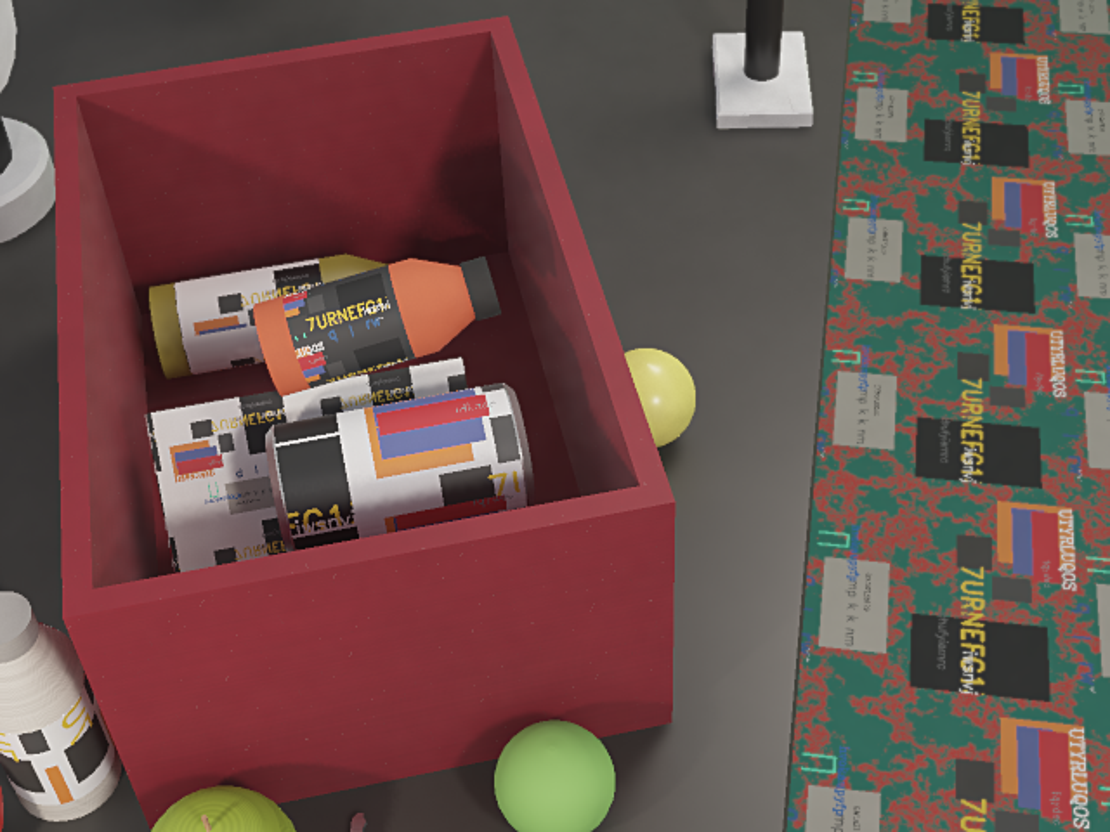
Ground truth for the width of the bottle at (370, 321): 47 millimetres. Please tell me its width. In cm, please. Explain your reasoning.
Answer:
Physical size = 4.7 cm (from the question)
So the width is 4.7 cm.
